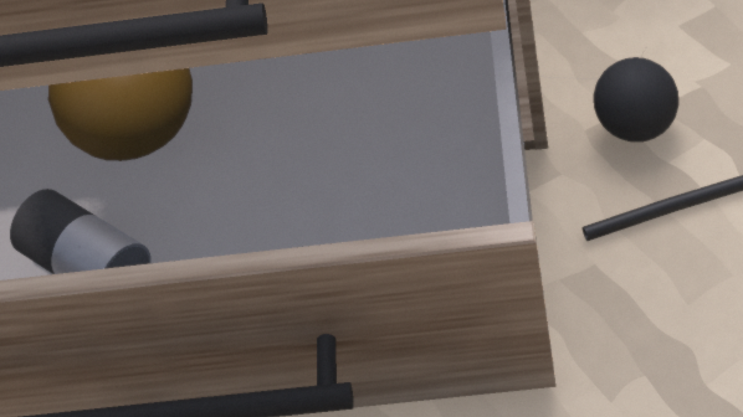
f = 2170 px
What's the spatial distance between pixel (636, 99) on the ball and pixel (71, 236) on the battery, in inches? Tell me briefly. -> Roughly 10.5 inches in a straight line.
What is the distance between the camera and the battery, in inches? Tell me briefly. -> About 38.6 inches.
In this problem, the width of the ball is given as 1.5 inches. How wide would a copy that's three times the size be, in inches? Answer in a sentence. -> That would be 4.5 inches.
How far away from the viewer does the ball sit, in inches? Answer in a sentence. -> The camera is 38.8 inches from the ball.
